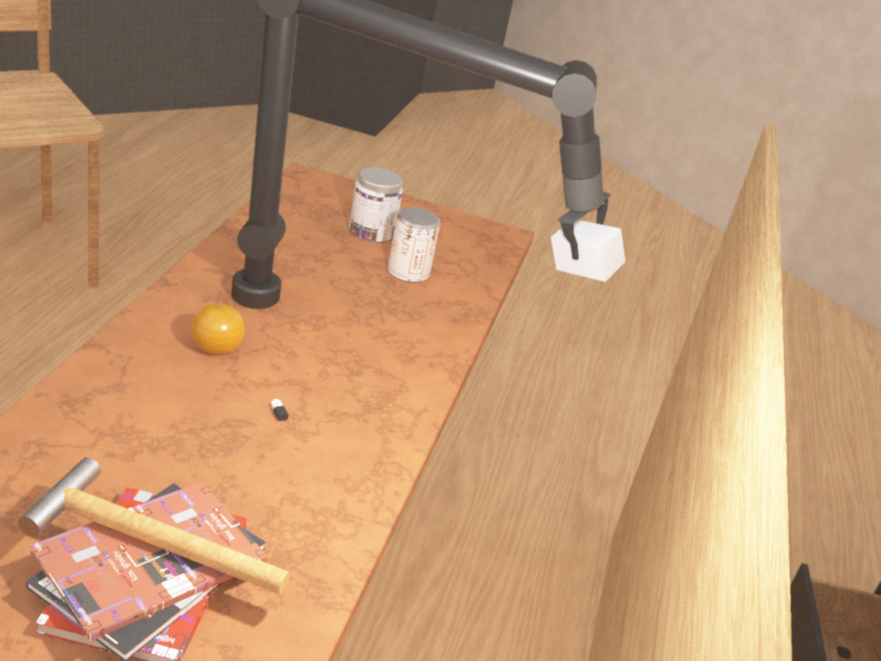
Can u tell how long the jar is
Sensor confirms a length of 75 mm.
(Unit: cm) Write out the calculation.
Physical size ≈ 7.5 cm (as stated)
Answer: 7.5 cm
